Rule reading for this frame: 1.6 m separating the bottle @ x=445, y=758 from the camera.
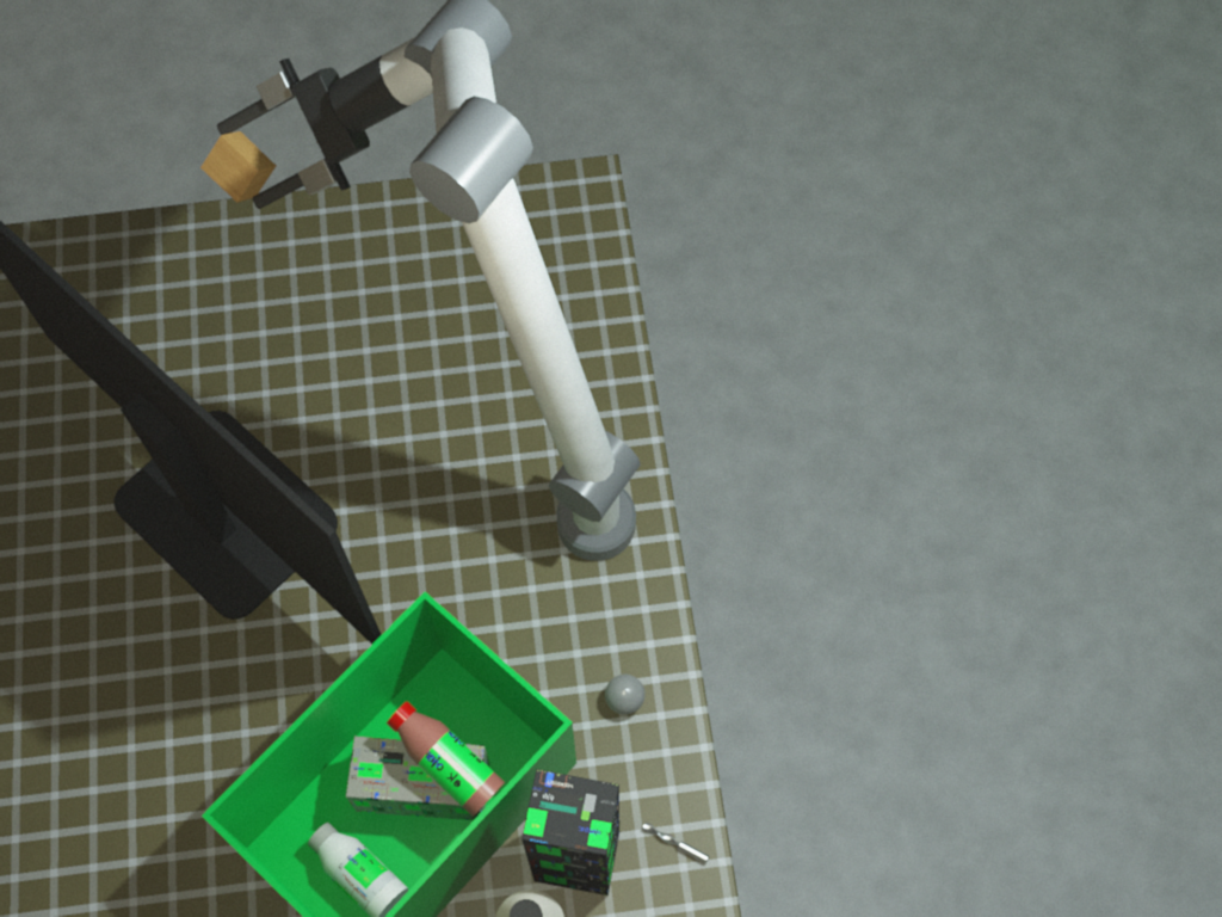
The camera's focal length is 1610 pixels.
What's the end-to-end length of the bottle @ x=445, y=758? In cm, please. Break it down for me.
Depth = 160.0 cm (as stated)
Edges: (396, 712), (488, 799)
Size in the image = √((488 - 396)² + (799 - 712)²) = 127 px
True size = depth × size in the image / focal length = 160.0 × 127 / 1610 = 12.6 cm
